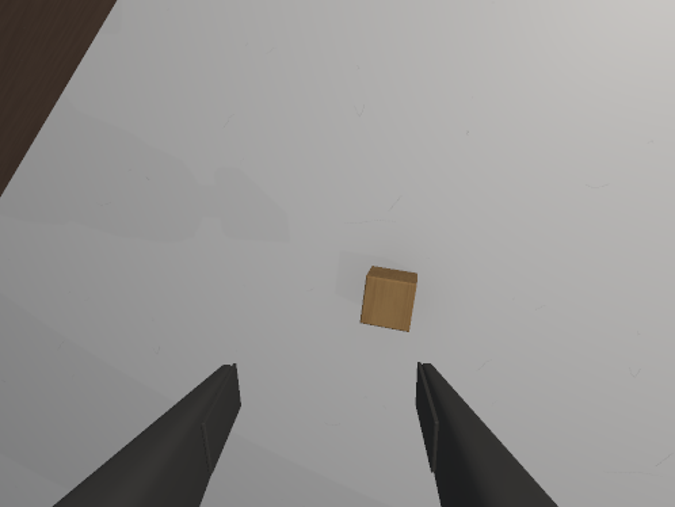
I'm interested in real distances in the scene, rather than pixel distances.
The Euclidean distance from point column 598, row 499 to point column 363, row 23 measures 0.34 m.
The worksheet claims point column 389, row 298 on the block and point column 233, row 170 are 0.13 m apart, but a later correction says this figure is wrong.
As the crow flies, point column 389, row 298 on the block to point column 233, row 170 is 0.137 m.
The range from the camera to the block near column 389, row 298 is 0.214 m.
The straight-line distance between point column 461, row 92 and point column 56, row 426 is 0.415 m.
